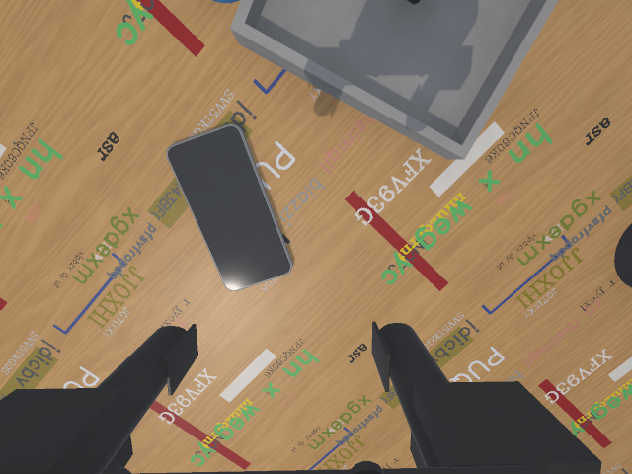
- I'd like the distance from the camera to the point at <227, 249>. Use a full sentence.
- The depth of the point at <227, 249> is 0.273 m.
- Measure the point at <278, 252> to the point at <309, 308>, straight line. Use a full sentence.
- From the point at <278, 252> to the point at <309, 308> it is 0.069 m.
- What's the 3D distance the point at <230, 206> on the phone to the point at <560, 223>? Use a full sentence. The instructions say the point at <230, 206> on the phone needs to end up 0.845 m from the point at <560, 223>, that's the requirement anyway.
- A straight line from the point at <230, 206> on the phone to the point at <560, 223> would be 0.315 m long.
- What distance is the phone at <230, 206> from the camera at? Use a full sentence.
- The phone at <230, 206> has a depth from the camera of 0.264 m.
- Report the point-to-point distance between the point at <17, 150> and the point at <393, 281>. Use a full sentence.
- The segment joining the point at <17, 150> and the point at <393, 281> has a length of 0.358 m.
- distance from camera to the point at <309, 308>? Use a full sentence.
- Along the camera's viewing axis, the point at <309, 308> is 0.3 m out.
